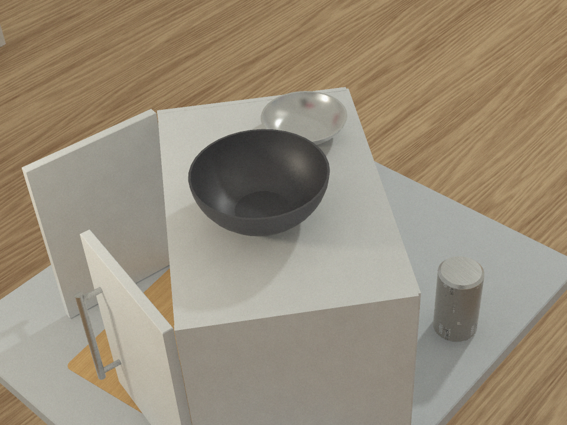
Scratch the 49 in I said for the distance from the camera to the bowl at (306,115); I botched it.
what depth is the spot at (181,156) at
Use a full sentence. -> The distance between the lens and the spot at (181,156) is 49.9 in.
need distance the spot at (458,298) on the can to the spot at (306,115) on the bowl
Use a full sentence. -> The spot at (458,298) on the can and the spot at (306,115) on the bowl are 13.3 in apart.
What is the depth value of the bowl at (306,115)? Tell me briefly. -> The bowl at (306,115) is at a depth of 51.8 in.
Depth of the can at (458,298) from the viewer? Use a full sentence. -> The z-distance from the camera to the can at (458,298) is 52.1 in.
